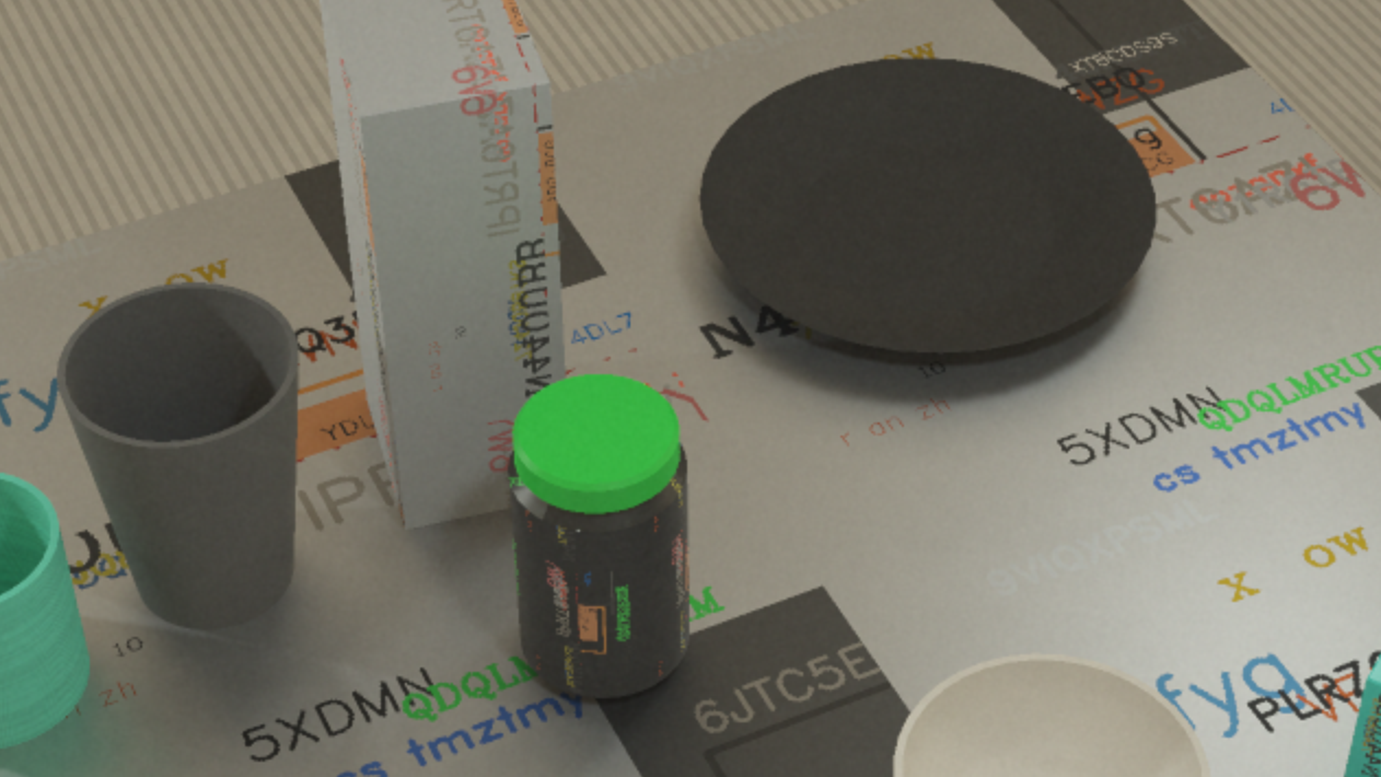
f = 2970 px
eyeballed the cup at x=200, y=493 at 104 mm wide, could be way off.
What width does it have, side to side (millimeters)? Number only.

77

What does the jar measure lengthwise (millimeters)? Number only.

124

